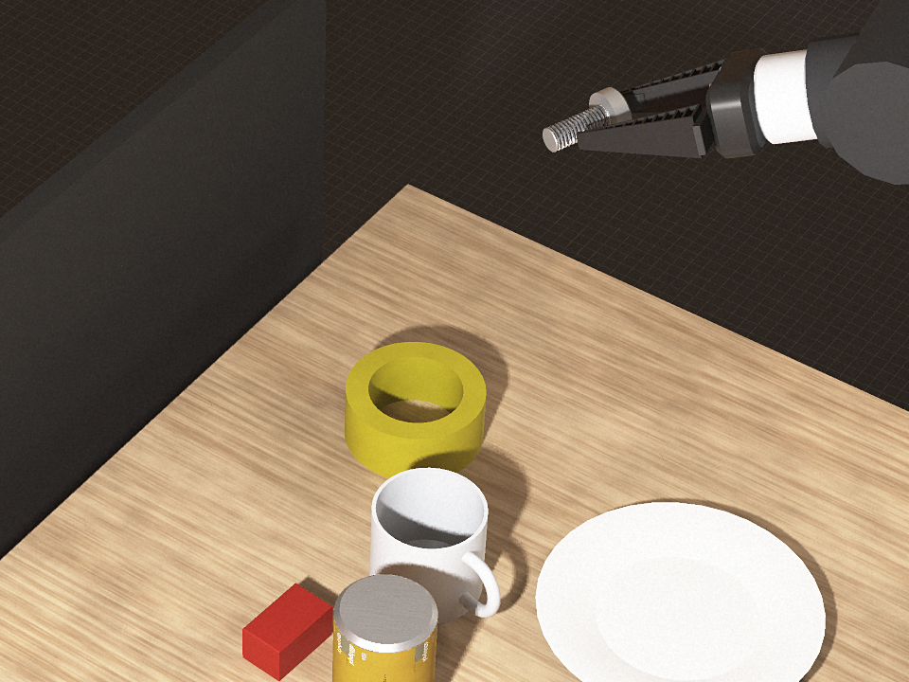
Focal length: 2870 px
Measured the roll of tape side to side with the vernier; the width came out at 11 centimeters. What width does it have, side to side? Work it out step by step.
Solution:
True span ≈ 11.0 cm (from the question)
Answer: 11.0 cm
